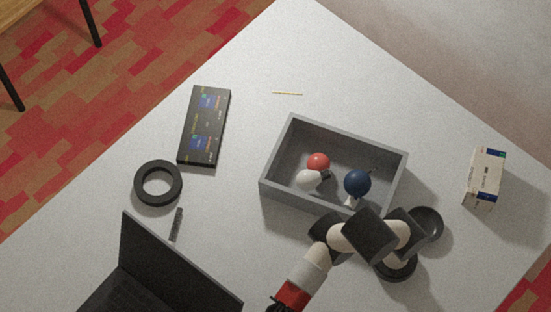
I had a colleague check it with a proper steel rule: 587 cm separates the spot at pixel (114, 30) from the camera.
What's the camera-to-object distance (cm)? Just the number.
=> 587
